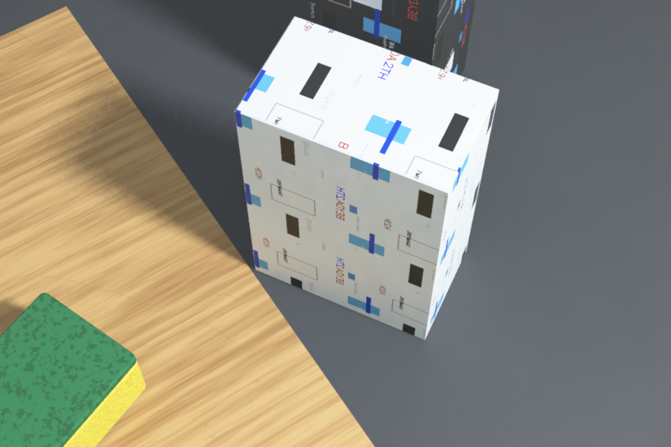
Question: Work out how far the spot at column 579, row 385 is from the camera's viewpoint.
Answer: It's about 0.596m away.

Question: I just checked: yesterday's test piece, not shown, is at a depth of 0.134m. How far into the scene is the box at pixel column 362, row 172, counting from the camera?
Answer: Estimated at 0.497m.

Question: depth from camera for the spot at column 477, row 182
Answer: It's about 0.565m away.

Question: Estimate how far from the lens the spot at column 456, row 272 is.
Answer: It's 0.628m away.

